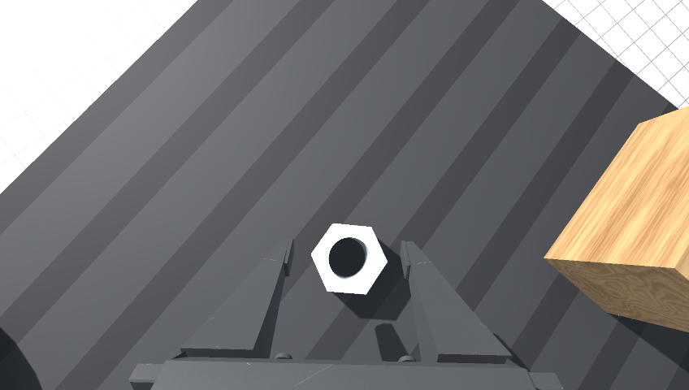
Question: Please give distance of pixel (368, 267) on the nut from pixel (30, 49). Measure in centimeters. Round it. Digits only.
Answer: 25

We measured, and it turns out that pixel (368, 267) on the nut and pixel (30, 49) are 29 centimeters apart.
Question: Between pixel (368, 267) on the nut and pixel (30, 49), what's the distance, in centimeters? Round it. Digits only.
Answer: 29

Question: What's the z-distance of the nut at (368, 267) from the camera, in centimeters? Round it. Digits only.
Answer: 23

